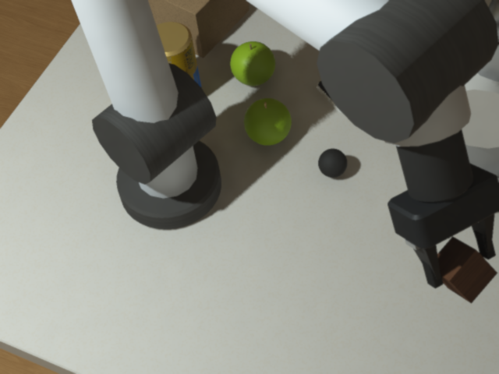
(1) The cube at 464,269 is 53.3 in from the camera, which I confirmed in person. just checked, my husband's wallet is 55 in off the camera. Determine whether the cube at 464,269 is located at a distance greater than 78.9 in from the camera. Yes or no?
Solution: no
